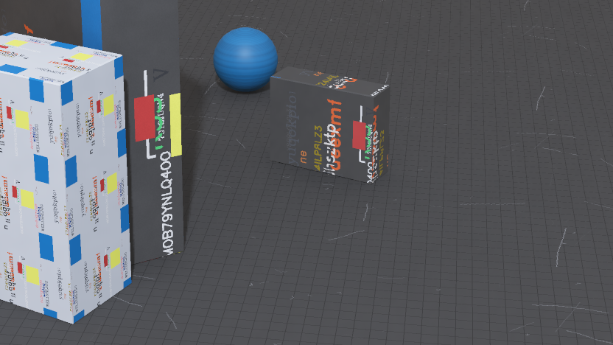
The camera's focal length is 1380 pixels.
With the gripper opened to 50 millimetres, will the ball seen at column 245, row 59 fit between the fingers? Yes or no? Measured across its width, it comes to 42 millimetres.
yes

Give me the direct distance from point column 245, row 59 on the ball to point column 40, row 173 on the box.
around 304 millimetres

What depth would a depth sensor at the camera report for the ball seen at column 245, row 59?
around 909 millimetres

